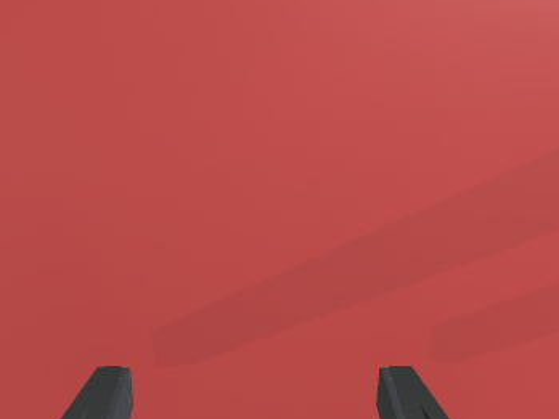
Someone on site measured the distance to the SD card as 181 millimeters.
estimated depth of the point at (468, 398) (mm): 116
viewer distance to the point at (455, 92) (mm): 88
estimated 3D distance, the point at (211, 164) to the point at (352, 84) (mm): 26
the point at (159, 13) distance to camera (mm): 81
